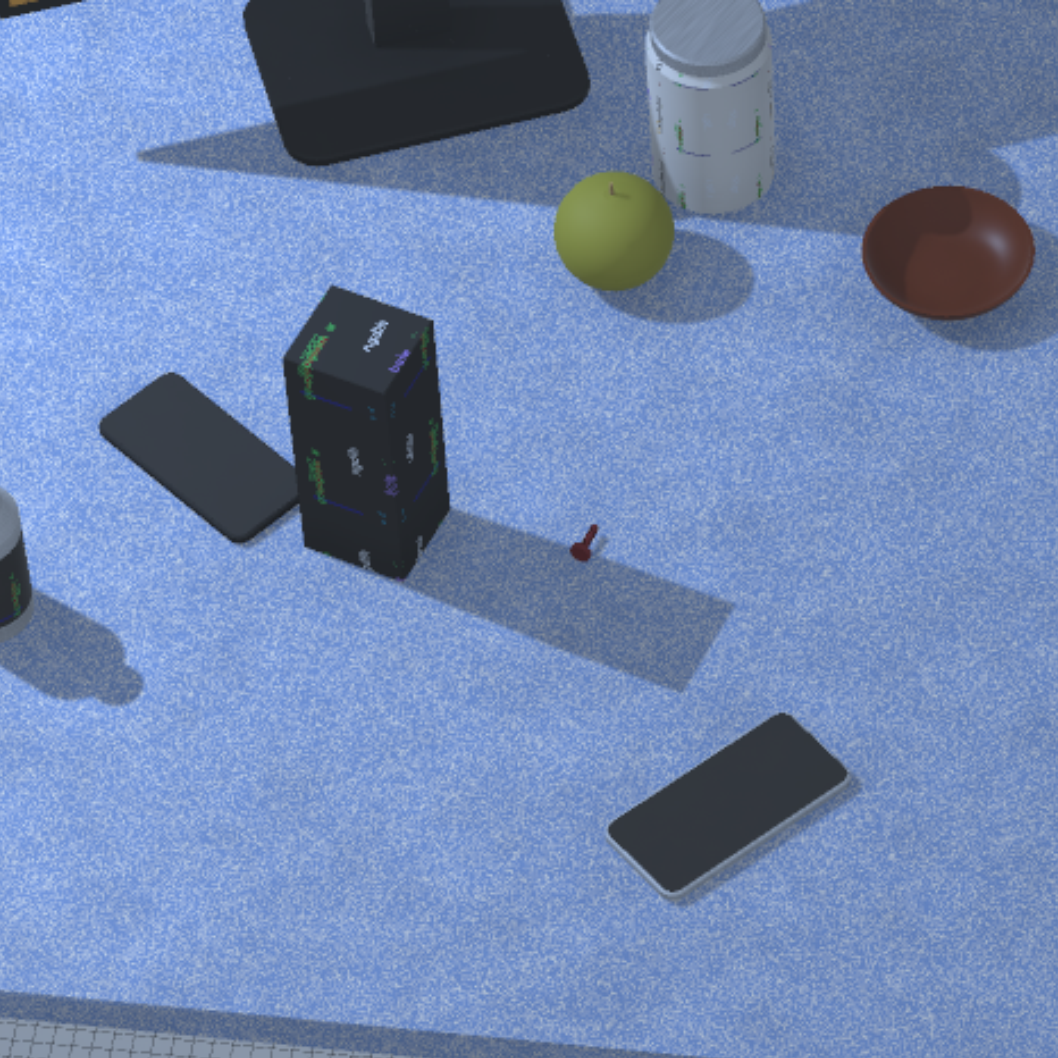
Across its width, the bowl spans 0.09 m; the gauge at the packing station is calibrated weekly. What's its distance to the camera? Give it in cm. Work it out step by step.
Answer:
Physical size: about 9.0 cm, as given
Endpoints: (861, 253), (1034, 253)
Size in pixels = 1034 - 861 = 173 px
Focal length: about 6970 px
Depth = focal length * physical size / size in pixels = 6970 * 9.0 / 173 = 362.6 cm
